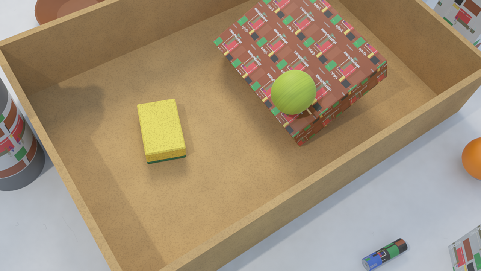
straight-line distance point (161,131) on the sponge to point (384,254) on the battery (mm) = 357
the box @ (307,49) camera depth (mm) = 697
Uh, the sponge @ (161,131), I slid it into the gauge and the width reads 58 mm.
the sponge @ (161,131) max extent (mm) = 93
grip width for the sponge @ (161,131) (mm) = 58
